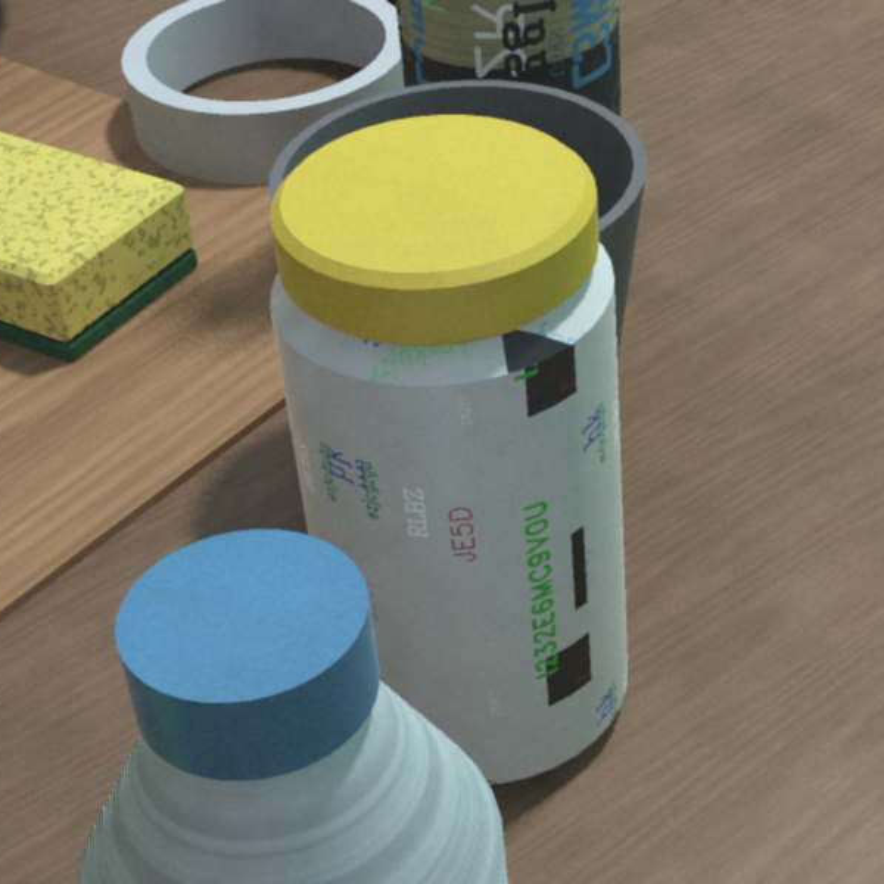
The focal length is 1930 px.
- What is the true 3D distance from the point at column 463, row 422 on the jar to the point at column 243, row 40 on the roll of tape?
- About 35.3 centimetres.
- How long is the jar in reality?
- 13.3 centimetres or so.
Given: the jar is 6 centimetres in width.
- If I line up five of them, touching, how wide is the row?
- Going by the figure you gave, it's 30 centimetres.
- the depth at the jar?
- Depth: 33.2 centimetres.
